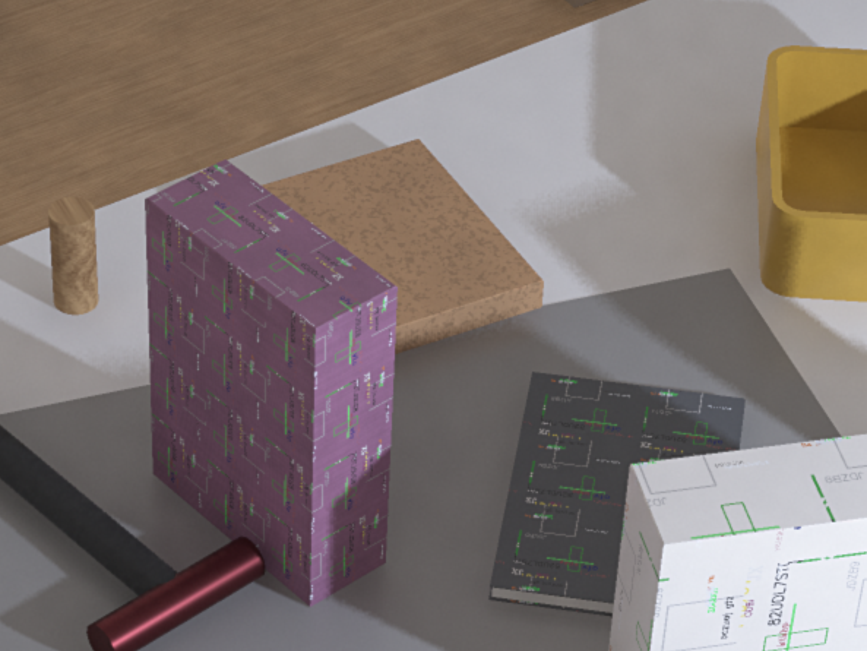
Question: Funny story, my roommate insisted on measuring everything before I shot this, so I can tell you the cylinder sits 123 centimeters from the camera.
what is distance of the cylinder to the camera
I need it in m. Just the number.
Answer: 1.23

